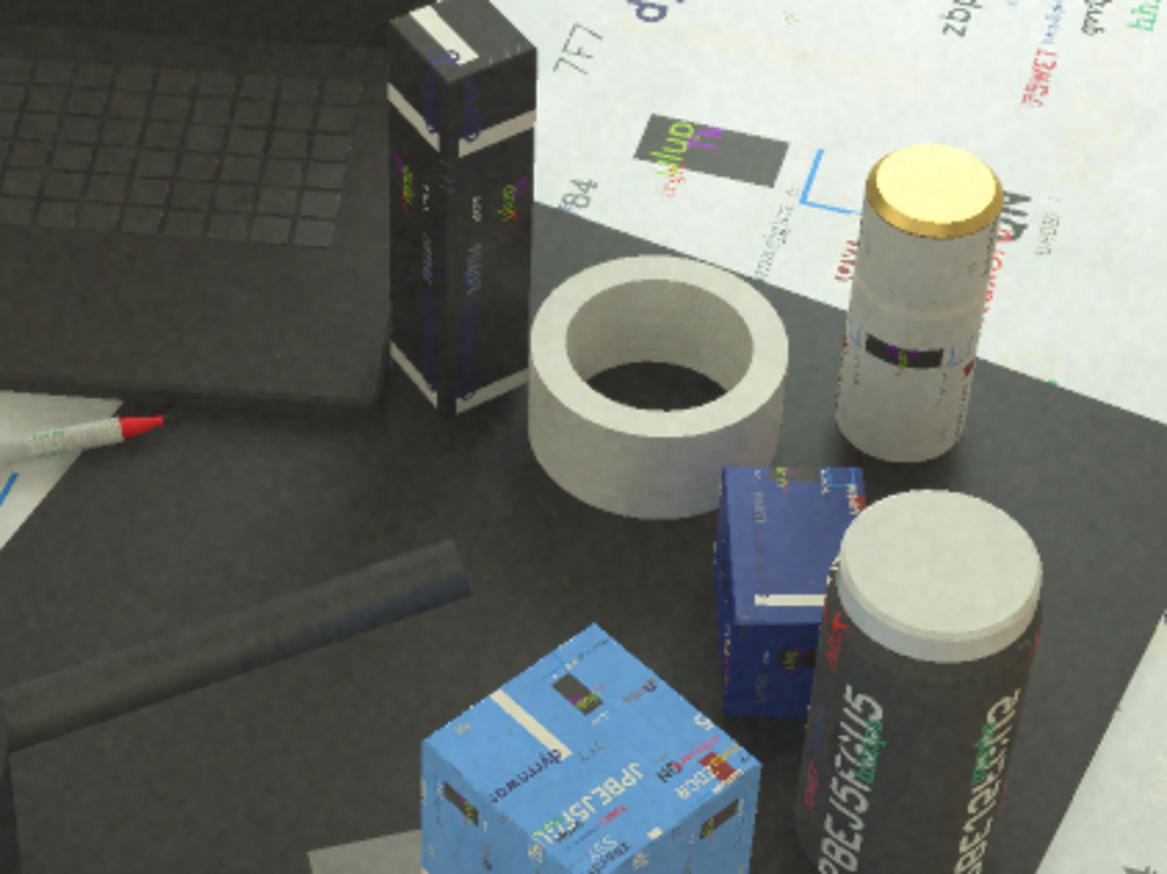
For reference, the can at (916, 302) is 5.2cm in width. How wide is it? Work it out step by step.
Actual size = 5.2 cm (from the question)
No estimate is needed, so the answer is 5.2 cm.
